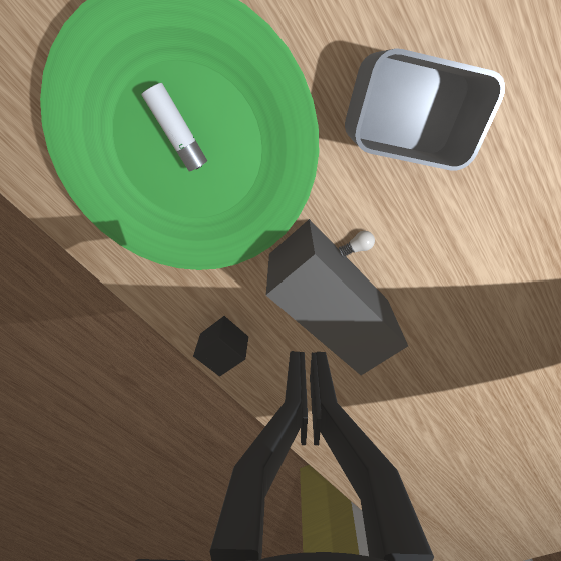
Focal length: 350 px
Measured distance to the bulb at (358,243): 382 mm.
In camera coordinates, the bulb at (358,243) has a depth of 382 mm.
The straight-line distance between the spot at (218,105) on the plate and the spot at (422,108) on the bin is 189 mm.
